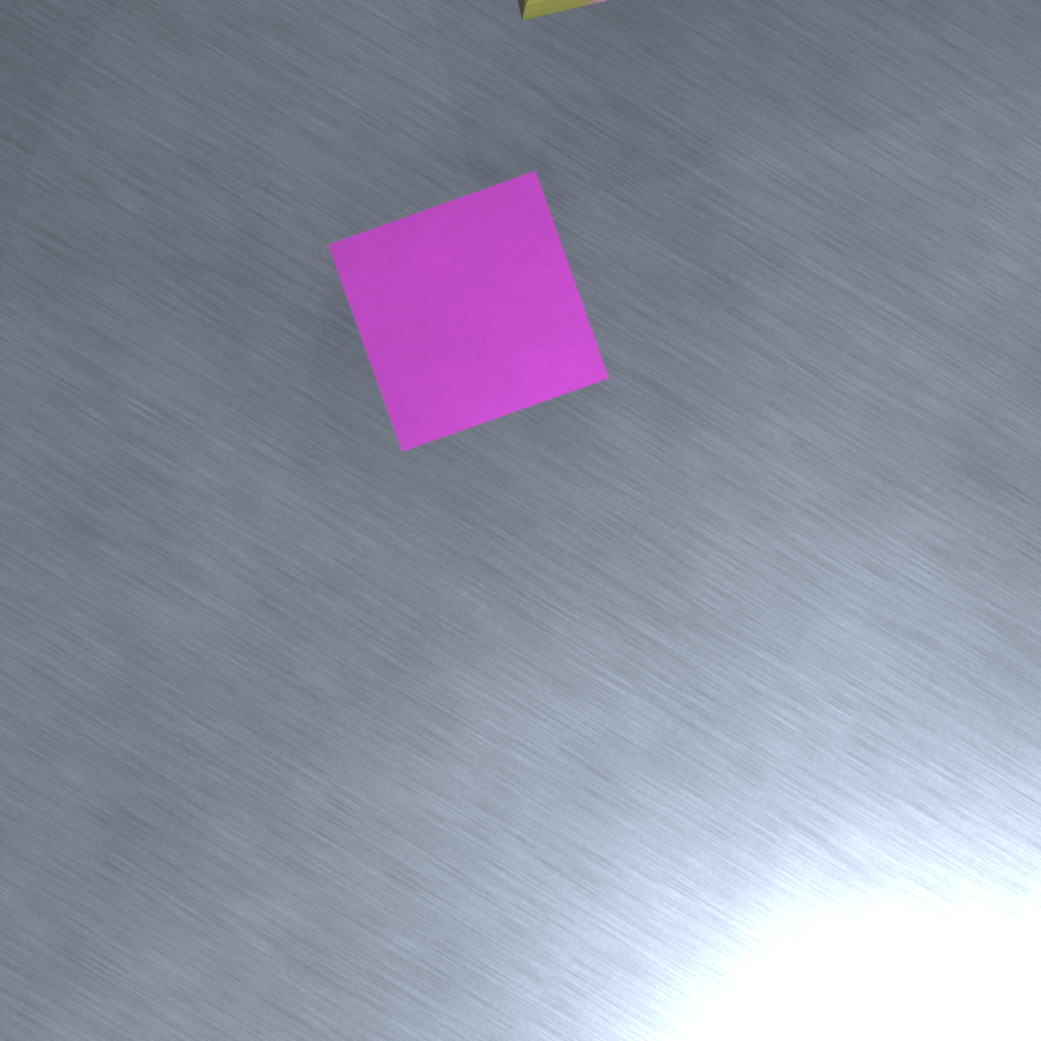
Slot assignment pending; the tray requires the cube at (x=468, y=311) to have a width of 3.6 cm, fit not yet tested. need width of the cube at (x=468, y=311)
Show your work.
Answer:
Distance from the camera ≈ 60.5 cm
Opposite edges: (366, 347), (571, 274)
Size in the image = √((571 - 366)² + (347 - 274)²) = 218 px
Focal length ≈ 3210 px
Actual size = distance from the camera × size in the image / focal length = 60.5 × 218 / 3210 = 4.1 cm
